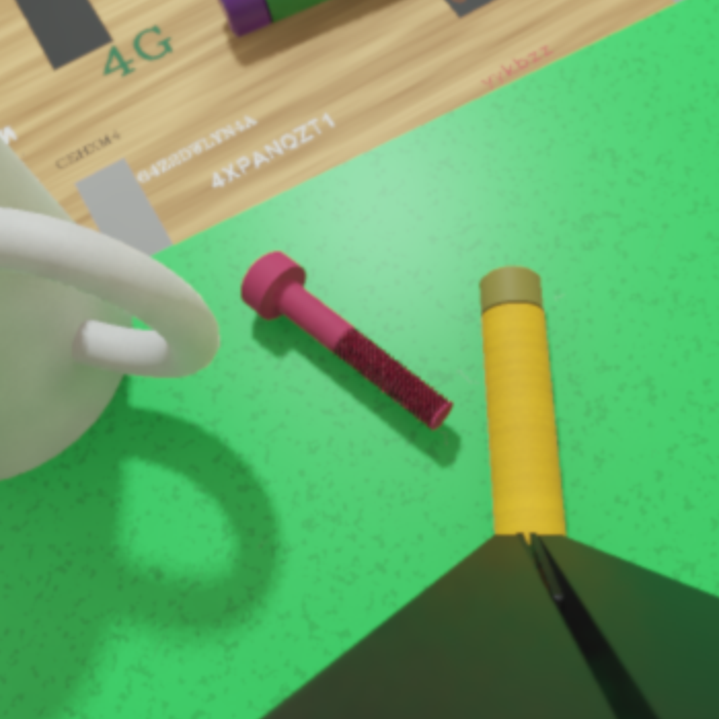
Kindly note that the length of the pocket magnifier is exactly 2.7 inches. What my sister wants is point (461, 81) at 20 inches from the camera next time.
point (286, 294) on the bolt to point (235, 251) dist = 1.1 inches
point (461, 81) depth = 8.7 inches
